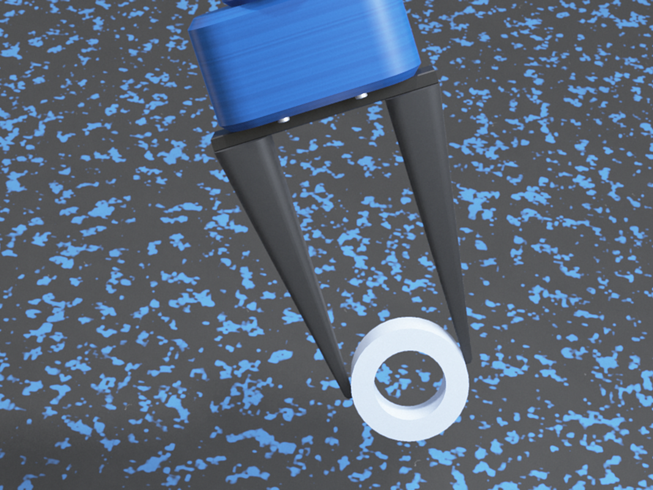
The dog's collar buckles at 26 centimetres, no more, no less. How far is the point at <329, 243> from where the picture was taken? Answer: around 113.4 centimetres
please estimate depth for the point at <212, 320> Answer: around 106.5 centimetres
